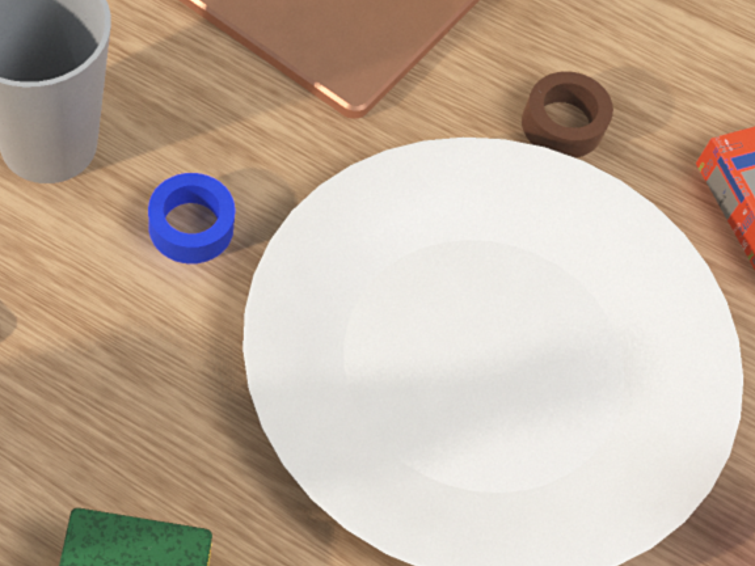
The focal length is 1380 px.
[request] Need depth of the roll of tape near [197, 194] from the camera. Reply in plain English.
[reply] Maybe 79 centimetres.
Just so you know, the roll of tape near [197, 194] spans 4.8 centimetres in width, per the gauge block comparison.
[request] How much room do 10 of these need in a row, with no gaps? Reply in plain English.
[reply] That would be 48 centimetres.
